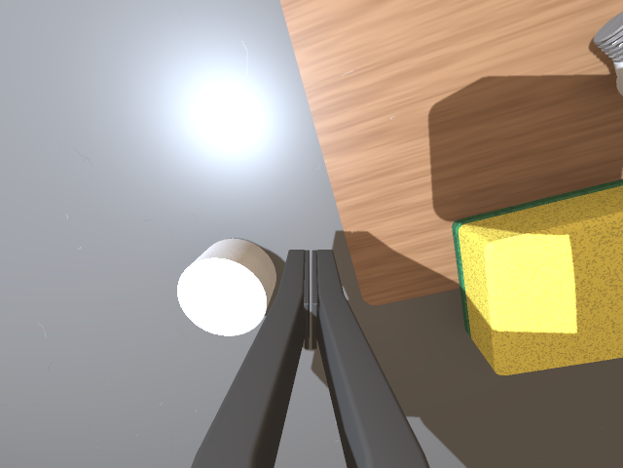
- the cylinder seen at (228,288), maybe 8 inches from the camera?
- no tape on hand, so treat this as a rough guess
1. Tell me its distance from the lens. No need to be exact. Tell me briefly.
The cylinder seen at (228,288) sits 5 inches from the camera.
